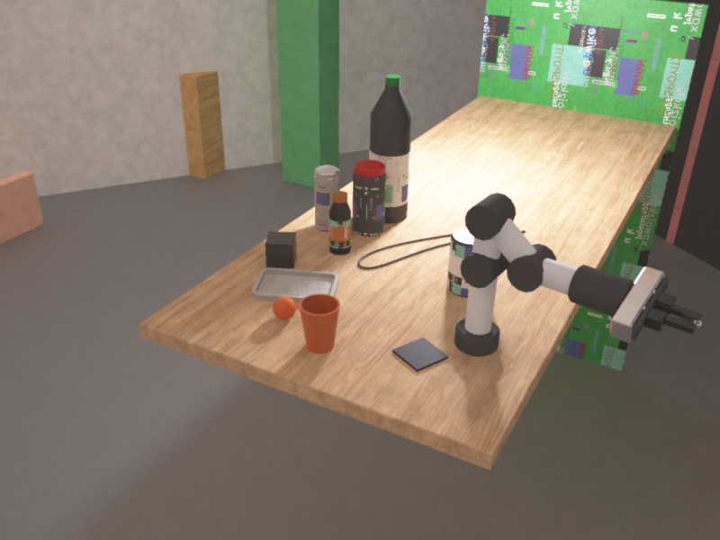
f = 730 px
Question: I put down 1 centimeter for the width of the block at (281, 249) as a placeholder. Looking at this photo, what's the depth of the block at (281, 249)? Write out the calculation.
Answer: Actual size ≈ 5.9 cm
Opposite edges: (265, 250), (296, 250)
Size in pixels = 296 − 265 = 31 px
Depth = focal length × actual size ÷ size in pixels = 730 × 5.9 ÷ 31 = 138.9 cm
